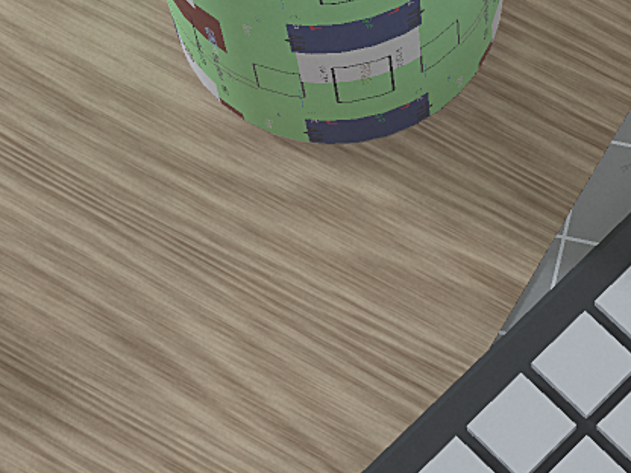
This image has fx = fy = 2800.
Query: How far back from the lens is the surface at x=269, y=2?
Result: 21.5 in
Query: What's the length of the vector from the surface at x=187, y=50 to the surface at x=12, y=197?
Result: 2 in
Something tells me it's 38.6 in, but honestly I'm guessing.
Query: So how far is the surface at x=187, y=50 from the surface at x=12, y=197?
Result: 2 in
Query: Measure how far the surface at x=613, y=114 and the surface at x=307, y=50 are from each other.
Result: 3.4 in
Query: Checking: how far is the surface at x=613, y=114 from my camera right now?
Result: 24.3 in
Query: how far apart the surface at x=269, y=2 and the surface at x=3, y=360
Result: 4.4 in
